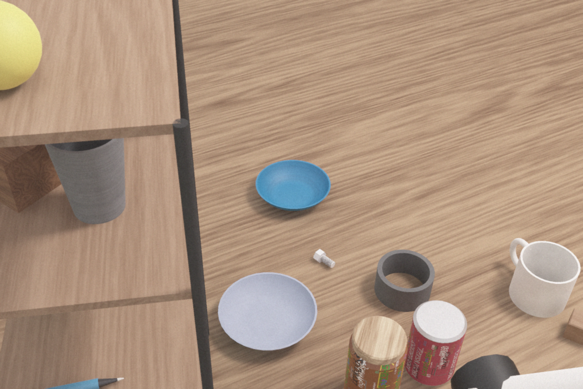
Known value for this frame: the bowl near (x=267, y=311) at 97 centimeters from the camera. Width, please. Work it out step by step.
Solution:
Depth = 97.0 cm (your figure)
Endpoints: (218, 311), (316, 311)
Size in pixels = 316 - 218 = 98 px
Focal length ≈ 710 px
True size = depth · size in pixels / focal length = 97.0 · 98 / 710 = 13.4 cm
